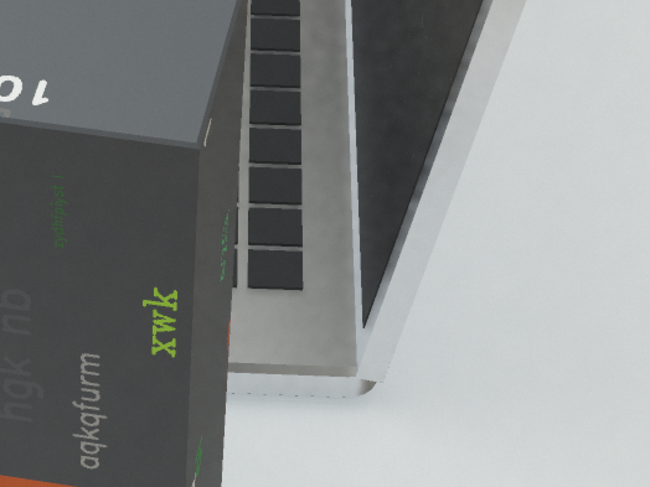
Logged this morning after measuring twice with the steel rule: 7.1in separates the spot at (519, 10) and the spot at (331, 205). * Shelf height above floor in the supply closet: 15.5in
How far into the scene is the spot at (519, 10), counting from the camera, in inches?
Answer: 31.7
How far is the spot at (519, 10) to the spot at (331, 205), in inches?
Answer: 7.1
